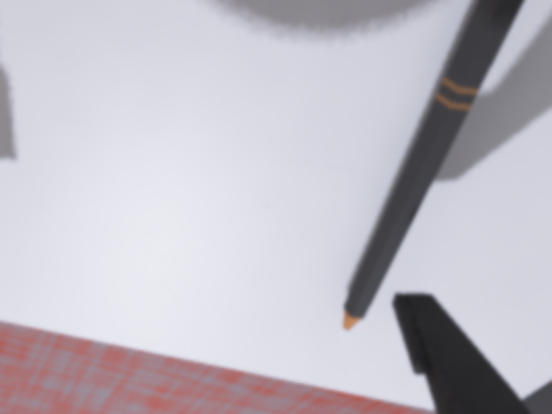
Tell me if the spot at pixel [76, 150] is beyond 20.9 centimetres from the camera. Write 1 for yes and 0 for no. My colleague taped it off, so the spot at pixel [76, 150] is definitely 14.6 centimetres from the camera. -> 0
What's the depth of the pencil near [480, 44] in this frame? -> 12.1 centimetres
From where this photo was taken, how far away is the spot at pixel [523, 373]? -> 24.4 centimetres
